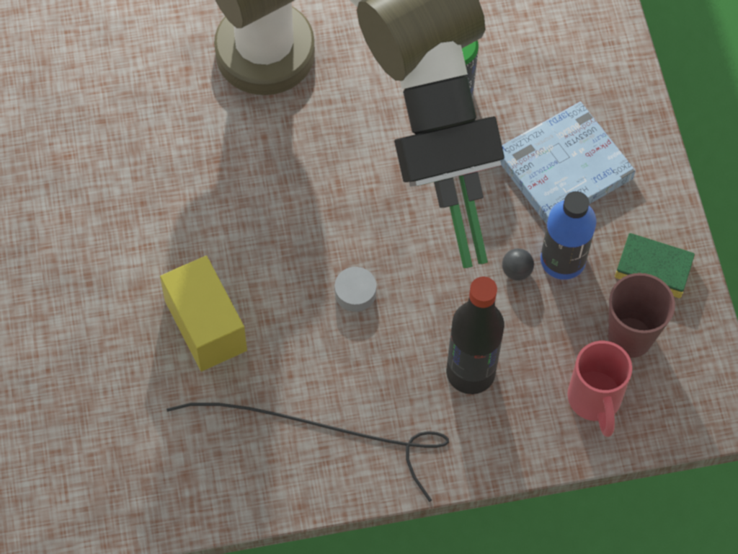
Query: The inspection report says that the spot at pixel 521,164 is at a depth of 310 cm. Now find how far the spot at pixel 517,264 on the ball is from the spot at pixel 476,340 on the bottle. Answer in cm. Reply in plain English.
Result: Straight line: 26 cm.
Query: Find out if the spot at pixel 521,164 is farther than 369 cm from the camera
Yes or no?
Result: No.
